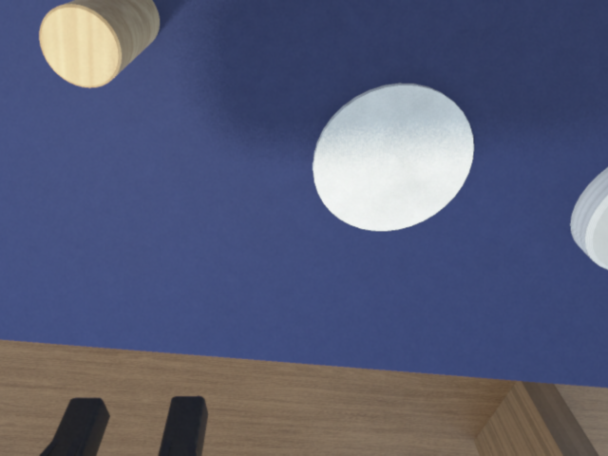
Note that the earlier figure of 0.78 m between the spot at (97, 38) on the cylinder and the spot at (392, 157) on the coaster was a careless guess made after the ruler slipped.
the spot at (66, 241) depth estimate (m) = 0.3
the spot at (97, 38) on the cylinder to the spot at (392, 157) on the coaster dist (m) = 0.17
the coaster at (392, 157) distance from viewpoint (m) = 0.27
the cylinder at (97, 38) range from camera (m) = 0.16
